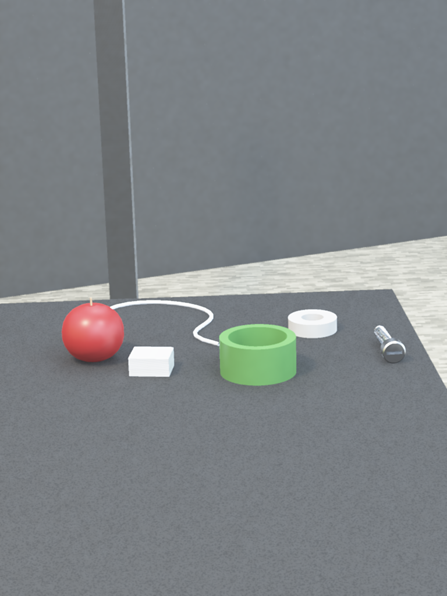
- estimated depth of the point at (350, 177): 16 ft
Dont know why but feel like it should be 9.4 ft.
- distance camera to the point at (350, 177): 16 ft
